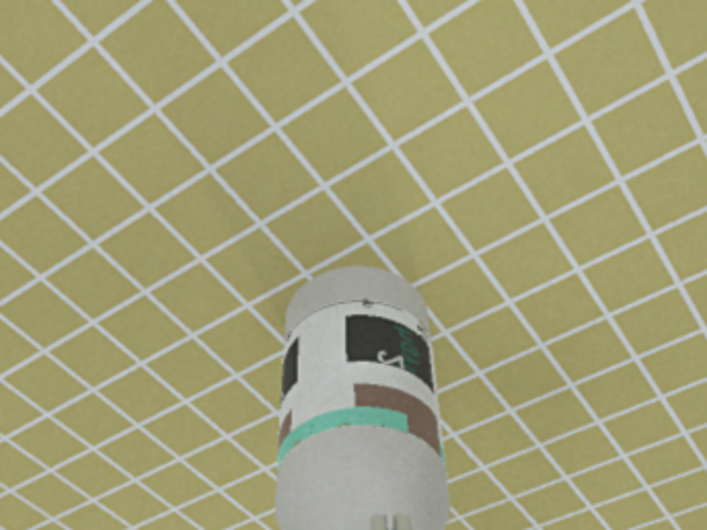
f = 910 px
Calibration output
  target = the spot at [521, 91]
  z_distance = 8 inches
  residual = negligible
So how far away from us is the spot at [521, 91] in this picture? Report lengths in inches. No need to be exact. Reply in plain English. The range from the camera to the spot at [521, 91] is 8 inches.
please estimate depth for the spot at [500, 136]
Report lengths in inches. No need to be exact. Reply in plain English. The depth of the spot at [500, 136] is 8 inches.
